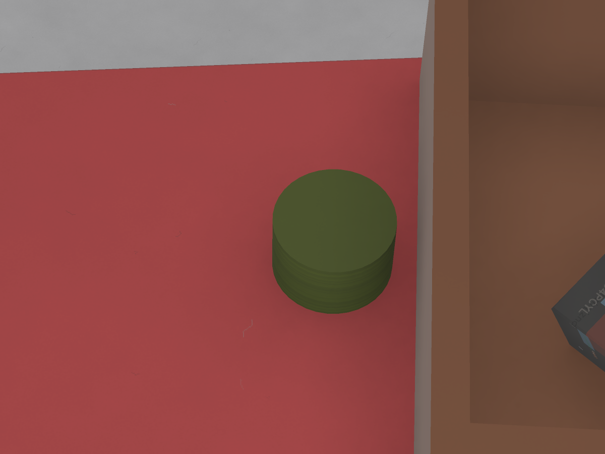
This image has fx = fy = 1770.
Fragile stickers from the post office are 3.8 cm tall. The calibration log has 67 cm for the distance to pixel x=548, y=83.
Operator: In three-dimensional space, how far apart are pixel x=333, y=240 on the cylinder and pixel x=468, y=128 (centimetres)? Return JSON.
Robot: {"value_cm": 6.5}
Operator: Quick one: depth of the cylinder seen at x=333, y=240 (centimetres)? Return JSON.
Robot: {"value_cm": 61.4}
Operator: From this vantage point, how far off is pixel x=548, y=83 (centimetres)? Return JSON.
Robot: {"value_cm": 67}
